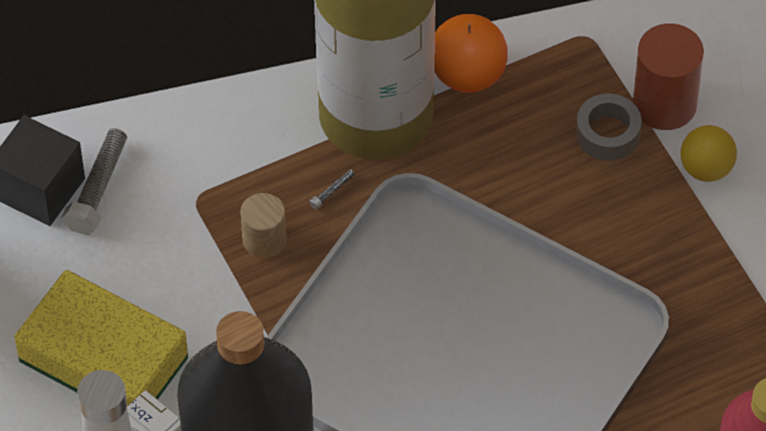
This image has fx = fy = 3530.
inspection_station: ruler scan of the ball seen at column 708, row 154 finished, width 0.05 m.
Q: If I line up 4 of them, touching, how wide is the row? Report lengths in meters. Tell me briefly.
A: That would be 0.2 m.
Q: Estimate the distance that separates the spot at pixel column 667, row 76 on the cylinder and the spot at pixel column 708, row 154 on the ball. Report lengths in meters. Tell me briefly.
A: It comes to 0.08 m.
